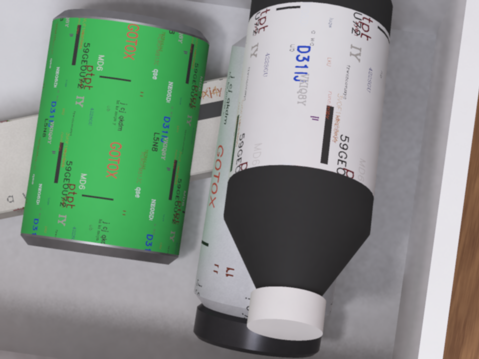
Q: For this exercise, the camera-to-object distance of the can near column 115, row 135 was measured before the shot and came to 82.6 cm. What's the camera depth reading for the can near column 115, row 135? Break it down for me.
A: Depth = 82.6 cm (from the question)
No estimate is needed, so the answer is 82.6 cm.
